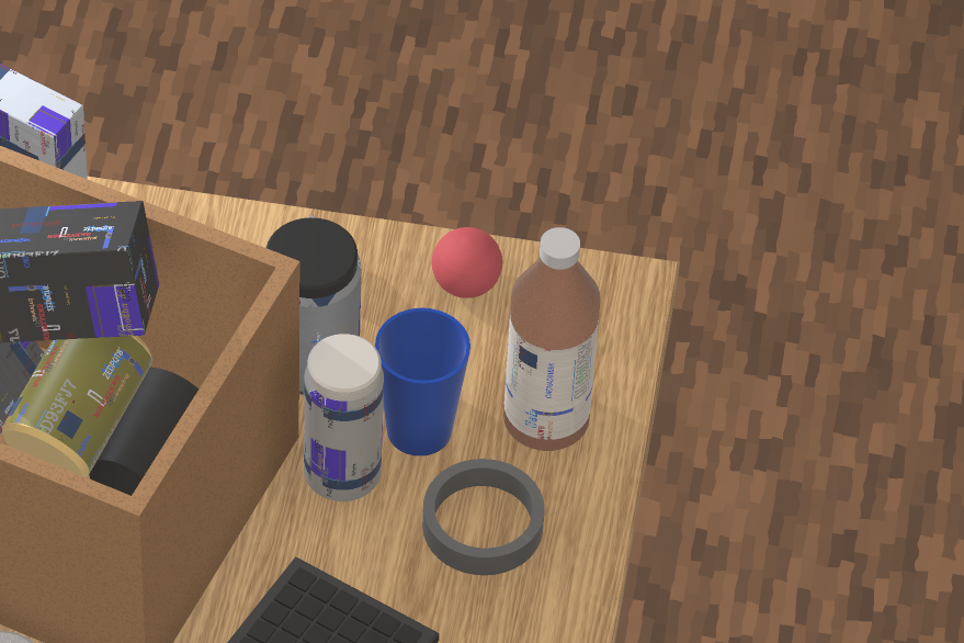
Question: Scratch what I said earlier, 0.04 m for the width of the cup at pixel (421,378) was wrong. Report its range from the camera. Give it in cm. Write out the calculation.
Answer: Real size ≈ 6.0 cm
Edges: (384, 382), (462, 382)
Size in pixels = 462 − 384 = 78 px
Focal length ≈ 4480 px
Distance = focal length × real size ÷ size in pixels = 4480 × 6.0 ÷ 78 = 344.6 cm
